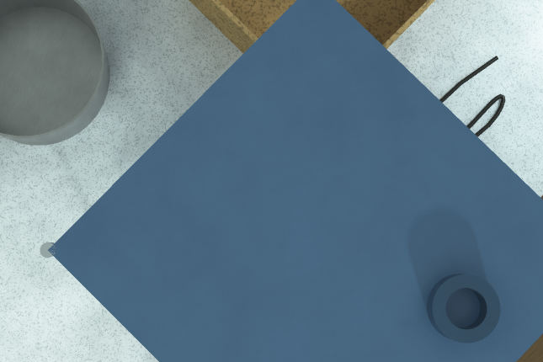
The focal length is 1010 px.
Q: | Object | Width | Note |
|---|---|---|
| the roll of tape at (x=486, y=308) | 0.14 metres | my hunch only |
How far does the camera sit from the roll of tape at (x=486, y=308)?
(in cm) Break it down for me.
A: Actual size ~ 5.7 cm
Edges: (427, 299), (499, 317)
Size in pixels = sqrt((499 - 427)**2 + (317 - 299)**2) = 74 px
Distance = focal length * actual size / size in pixels = 1010 * 5.7 / 74 = 77.8 cm
